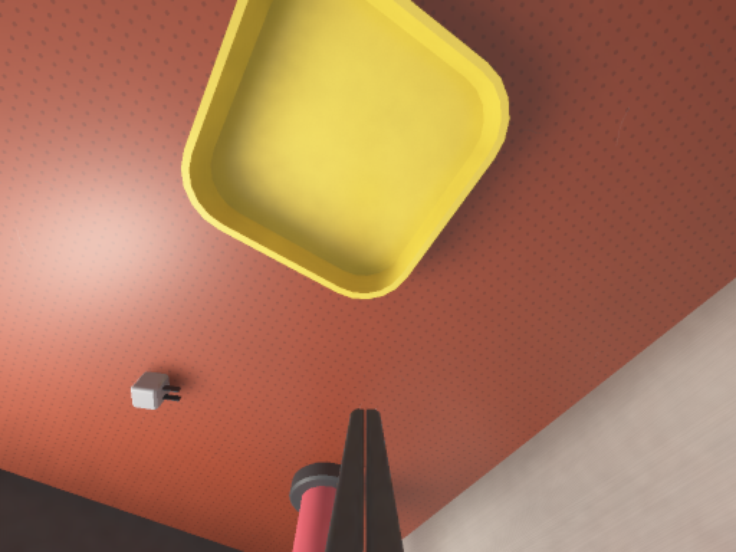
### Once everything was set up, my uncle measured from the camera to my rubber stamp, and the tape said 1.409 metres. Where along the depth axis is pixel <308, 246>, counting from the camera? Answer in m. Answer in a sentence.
The distance from the camera to pixel <308, 246> is 0.29 metres.

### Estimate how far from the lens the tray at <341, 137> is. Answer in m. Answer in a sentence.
Relative to the camera, the tray at <341, 137> sits at a depth of 0.253 metres.

